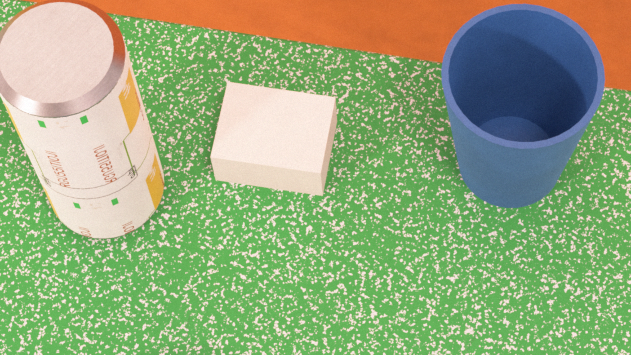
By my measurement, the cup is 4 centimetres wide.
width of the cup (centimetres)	4
